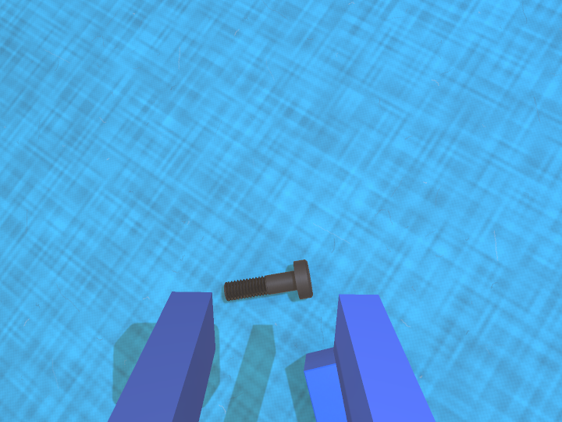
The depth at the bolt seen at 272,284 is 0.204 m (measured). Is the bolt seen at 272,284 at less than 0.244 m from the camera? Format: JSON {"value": true}
